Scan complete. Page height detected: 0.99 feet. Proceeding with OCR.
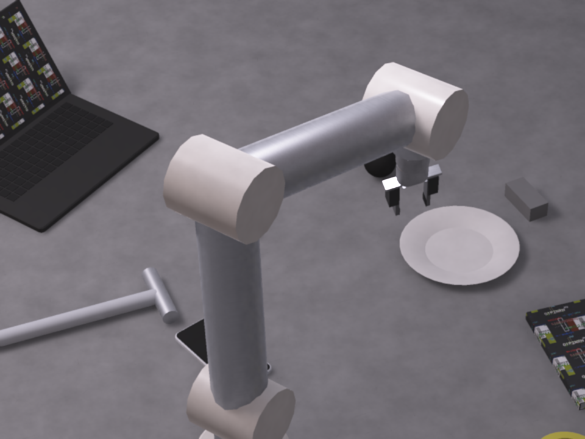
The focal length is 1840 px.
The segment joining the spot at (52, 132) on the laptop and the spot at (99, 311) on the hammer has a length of 1.6 feet.
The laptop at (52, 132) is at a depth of 10.7 feet.
